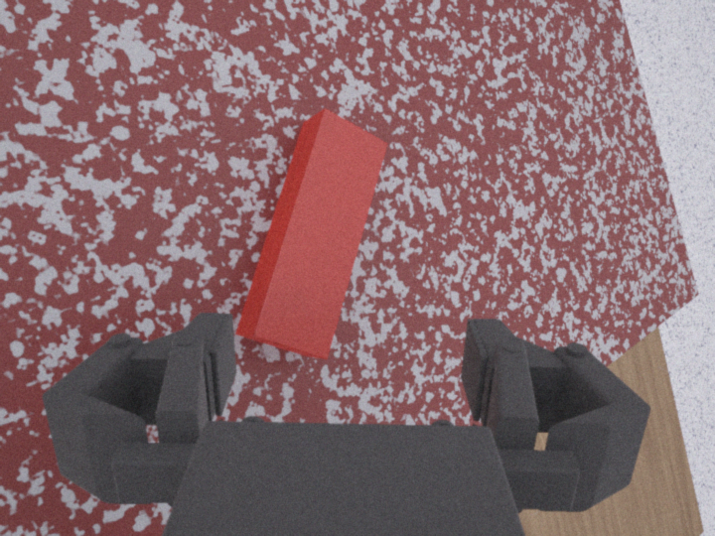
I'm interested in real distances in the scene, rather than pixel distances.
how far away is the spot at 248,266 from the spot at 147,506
76 mm.
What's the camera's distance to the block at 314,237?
177 mm.
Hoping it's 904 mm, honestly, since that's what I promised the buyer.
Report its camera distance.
177 mm.
